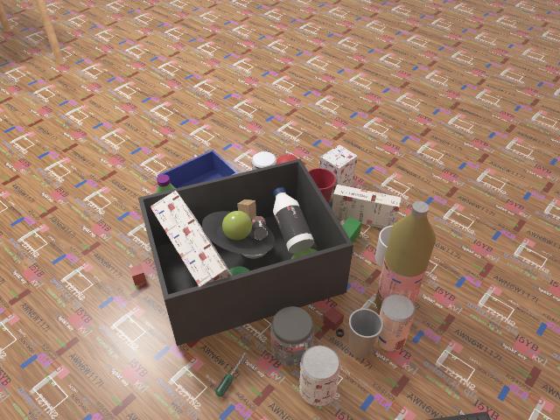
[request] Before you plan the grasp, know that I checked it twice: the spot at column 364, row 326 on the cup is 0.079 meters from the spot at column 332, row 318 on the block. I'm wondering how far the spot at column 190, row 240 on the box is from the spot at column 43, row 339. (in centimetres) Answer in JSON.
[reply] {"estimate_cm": 44.8}
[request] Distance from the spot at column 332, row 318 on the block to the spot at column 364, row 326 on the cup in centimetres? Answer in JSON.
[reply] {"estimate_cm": 7.9}
